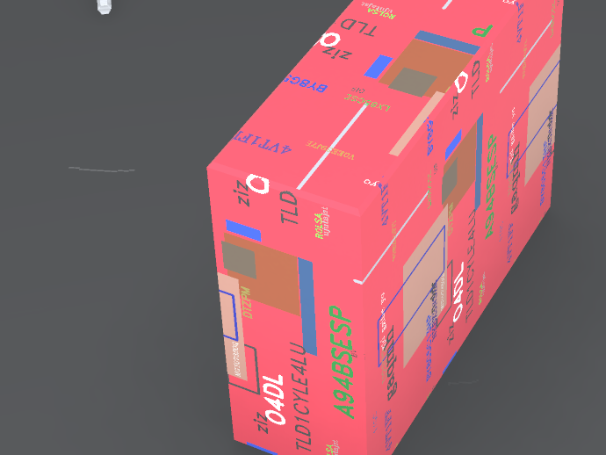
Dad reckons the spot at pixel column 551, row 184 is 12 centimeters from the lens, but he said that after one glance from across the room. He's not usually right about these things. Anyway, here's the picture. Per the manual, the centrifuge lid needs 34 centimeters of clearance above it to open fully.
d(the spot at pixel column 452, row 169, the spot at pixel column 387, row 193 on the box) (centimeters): 3
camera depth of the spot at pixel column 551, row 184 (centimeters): 36
